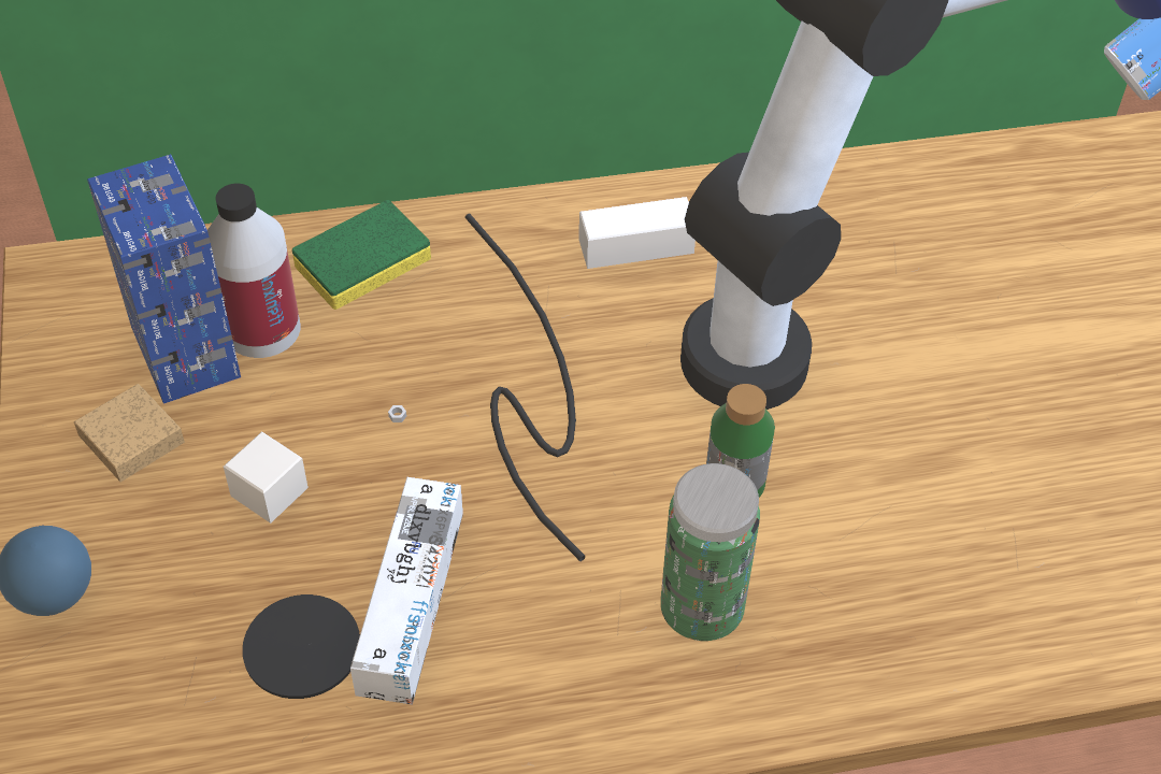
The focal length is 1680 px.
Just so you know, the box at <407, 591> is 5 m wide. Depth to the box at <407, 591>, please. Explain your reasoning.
5 m can't be right, so I'll go by the picture.
Actual size ≈ 4.8 cm
Endpoints: (376, 582), (439, 598)
Apparent size = sqrt((439 - 376)^2 + (598 - 582)^2) = 65 px
Depth = focal length * actual size / apparent size = 1680 * 4.8 / 65 = 124.1 cm
